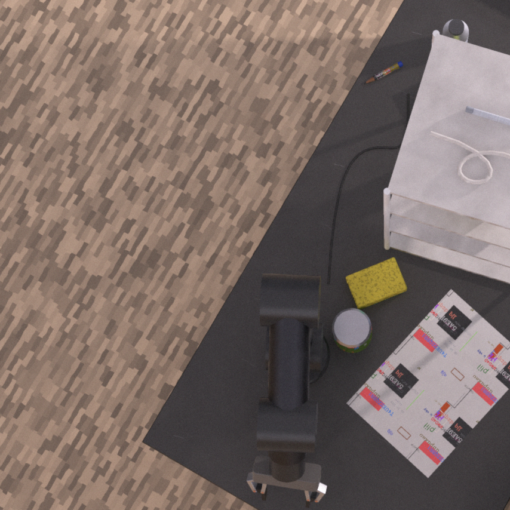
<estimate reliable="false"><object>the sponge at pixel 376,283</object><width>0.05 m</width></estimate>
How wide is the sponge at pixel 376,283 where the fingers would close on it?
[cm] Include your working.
Depth ≈ 396.0 cm
Opposite edges: (369, 267), (383, 300)
Apparent span = √((383 − 369)² + (300 − 267)²) = 36 px
Focal length ≈ 2080 px
Real span = depth × apparent span / focal length = 396.0 × 36 / 2080 = 6.9 cm
